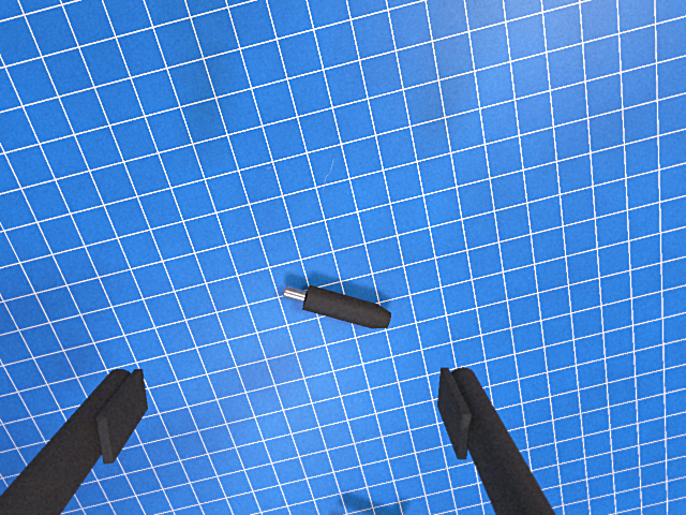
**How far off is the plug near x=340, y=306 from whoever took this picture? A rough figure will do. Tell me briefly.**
The camera is 0.21 m from the plug near x=340, y=306.

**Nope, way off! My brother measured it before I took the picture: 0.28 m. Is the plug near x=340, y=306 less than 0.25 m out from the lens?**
nope

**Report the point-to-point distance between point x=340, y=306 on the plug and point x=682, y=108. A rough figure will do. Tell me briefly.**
0.24 m

